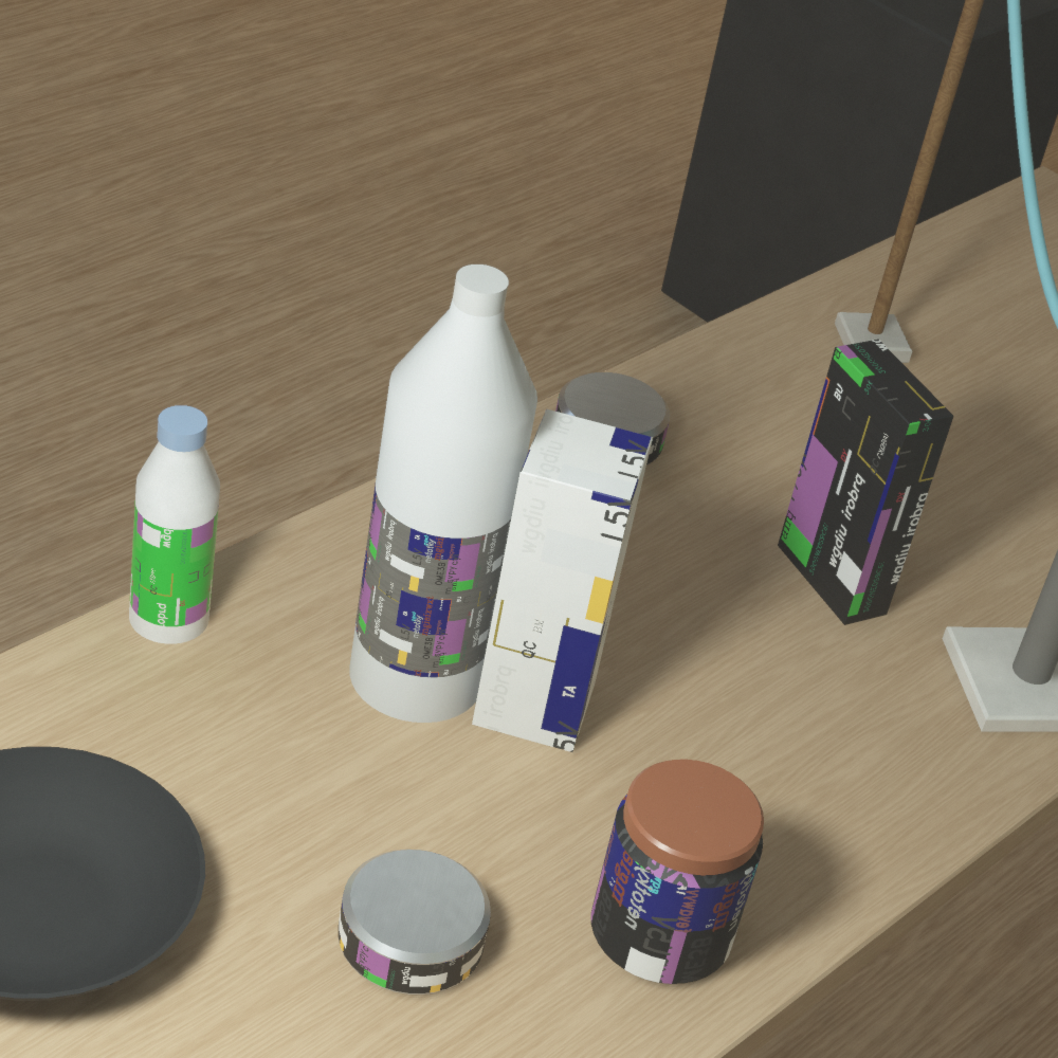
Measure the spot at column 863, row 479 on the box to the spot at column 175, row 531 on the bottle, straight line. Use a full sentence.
The distance from the spot at column 863, row 479 on the box to the spot at column 175, row 531 on the bottle is 0.46 metres.

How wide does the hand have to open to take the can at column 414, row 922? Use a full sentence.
For the can at column 414, row 922, the width is 0.08 metres.

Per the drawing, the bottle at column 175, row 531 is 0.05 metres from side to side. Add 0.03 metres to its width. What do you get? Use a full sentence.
That comes to 0.08 metres.

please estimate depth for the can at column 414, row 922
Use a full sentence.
Seen from the camera, the can at column 414, row 922 lies at a depth of 1.27 metres.

